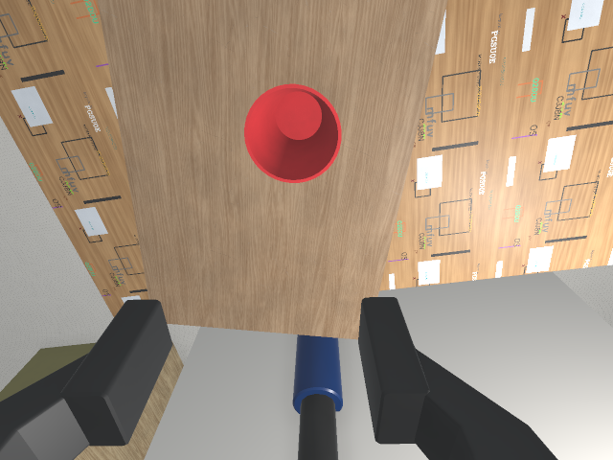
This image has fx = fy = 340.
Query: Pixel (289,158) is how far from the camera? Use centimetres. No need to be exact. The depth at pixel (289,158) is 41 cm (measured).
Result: That's 41 cm.
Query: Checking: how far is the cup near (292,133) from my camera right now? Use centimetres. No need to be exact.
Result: That's 46 cm.
